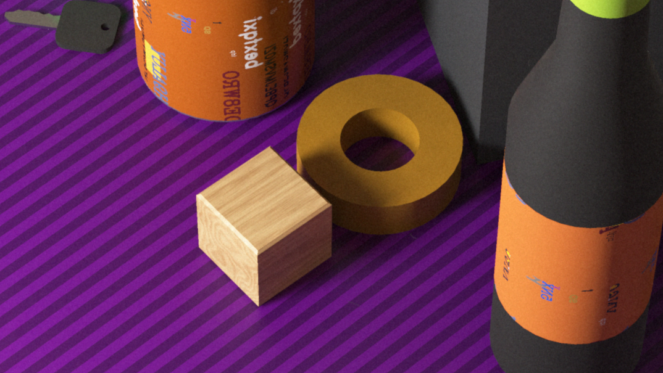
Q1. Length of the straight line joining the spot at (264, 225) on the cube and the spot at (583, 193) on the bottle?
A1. 0.16 metres

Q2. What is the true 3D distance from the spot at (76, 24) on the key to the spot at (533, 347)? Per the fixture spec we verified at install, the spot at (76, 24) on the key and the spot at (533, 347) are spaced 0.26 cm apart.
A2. 0.26 cm can't be right. It looks like about 0.258 metres.

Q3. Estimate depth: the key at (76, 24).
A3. 1.271 metres

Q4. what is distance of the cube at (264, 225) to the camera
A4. 1.168 metres

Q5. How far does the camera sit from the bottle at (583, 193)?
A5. 1.057 metres

